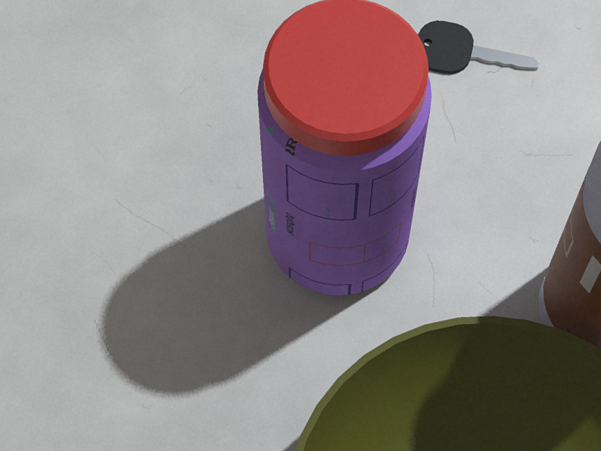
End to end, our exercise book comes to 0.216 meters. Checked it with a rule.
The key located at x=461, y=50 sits 0.669 meters from the camera.
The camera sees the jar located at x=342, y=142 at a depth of 0.491 meters.
